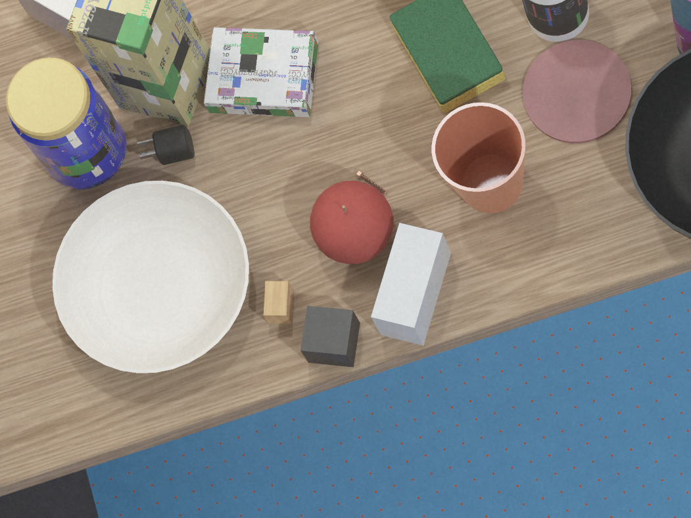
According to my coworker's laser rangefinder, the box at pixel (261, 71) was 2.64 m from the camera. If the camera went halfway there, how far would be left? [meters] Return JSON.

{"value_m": 1.32}

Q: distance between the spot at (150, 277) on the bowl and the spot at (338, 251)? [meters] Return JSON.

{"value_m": 0.18}

